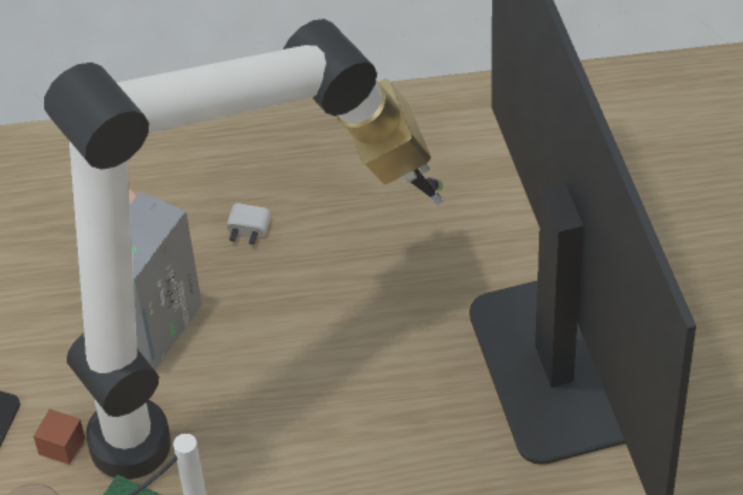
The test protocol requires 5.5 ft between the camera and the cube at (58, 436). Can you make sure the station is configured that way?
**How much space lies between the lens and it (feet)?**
around 7.5 ft

